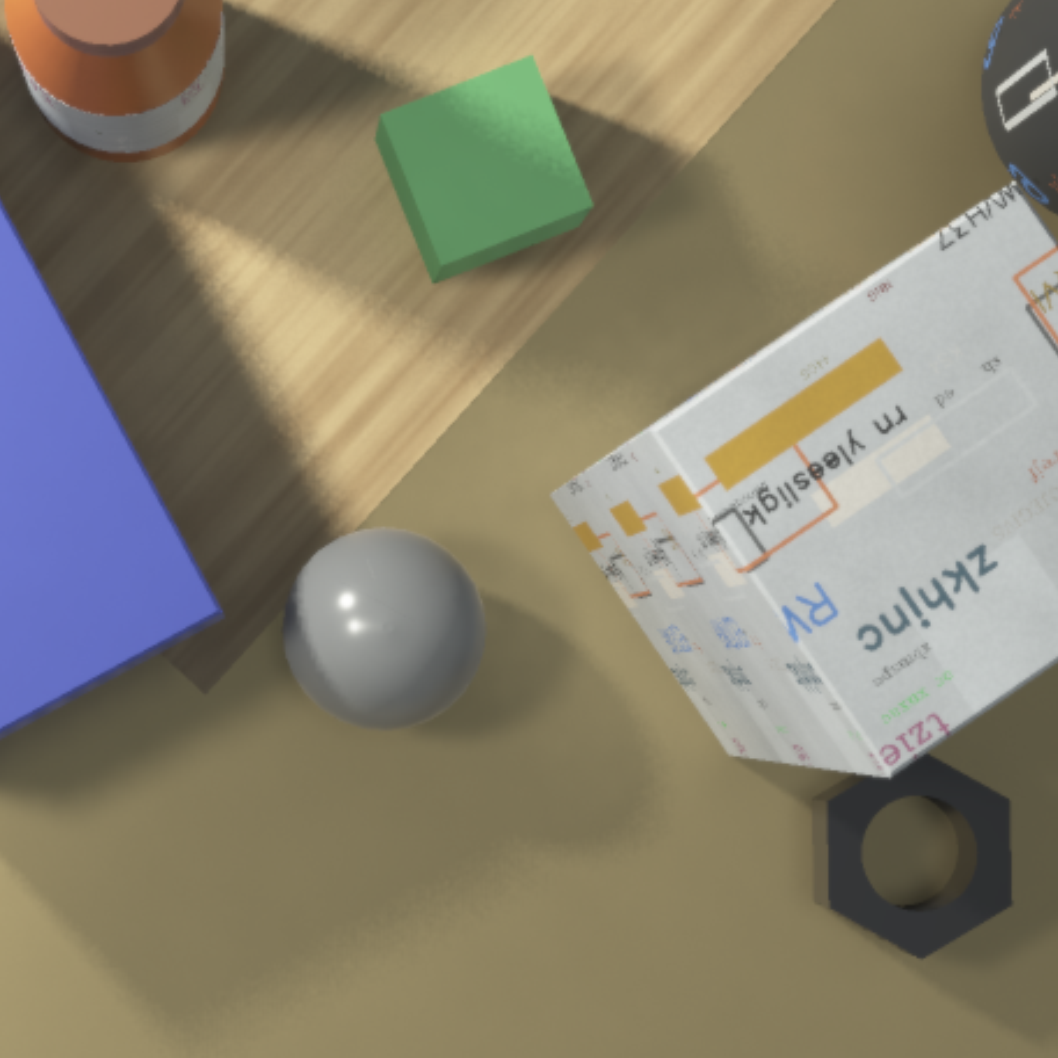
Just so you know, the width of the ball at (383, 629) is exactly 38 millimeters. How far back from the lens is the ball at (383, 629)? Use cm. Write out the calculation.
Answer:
Actual size: about 3.8 cm (as stated)
Endpoints: (312, 557), (455, 700)
Size in pixels = sqrt((455 - 312)^2 + (700 - 557)^2) = 202 px
Focal length: about 3550 px
Depth = focal length * actual size / size in pixels = 3550 * 3.8 / 202 = 66.8 cm
